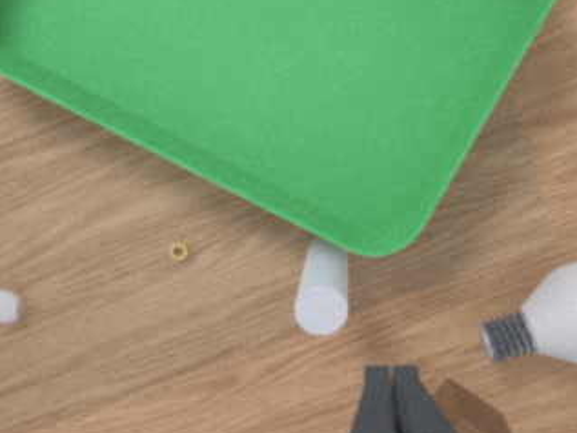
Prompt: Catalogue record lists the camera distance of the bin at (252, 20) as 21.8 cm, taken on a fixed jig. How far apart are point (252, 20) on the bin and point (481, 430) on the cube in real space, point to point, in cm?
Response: 19.1

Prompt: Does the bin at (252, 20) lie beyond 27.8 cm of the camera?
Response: No.

